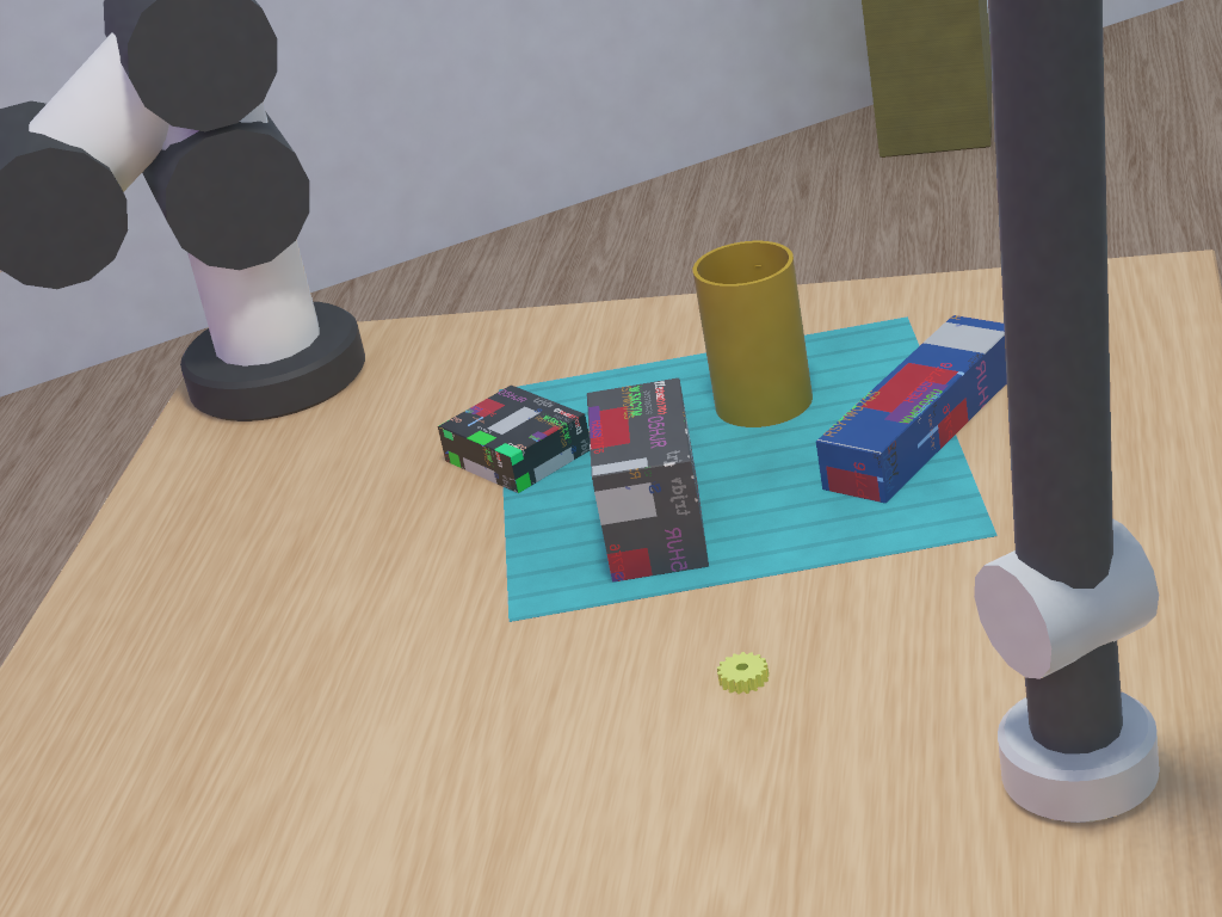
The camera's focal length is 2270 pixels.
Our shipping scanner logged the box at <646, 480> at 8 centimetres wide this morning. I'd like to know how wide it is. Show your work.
Physical span ≈ 8.0 cm, as given
So the width is 8.0 cm.
